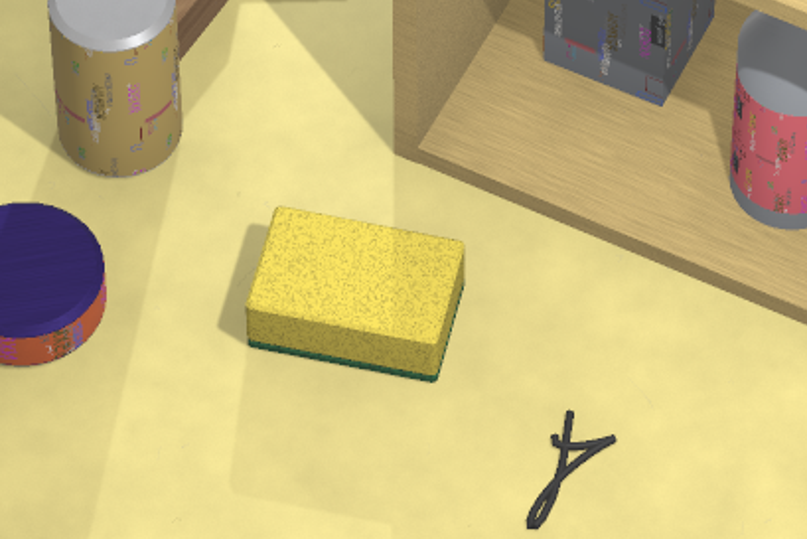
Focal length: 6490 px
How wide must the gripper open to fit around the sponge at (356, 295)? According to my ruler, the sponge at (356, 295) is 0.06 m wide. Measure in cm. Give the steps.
Actual size = 6.0 cm (given)
There's nothing to calculate: the width is 6.0 cm.
